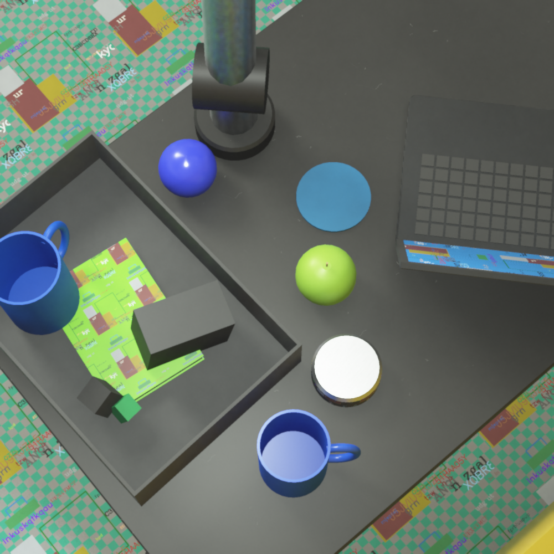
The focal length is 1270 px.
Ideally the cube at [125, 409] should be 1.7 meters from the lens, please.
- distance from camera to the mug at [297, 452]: 1.52 meters.
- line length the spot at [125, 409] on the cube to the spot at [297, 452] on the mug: 0.21 meters.
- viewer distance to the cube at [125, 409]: 1.5 meters.
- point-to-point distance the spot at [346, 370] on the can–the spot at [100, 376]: 0.3 meters.
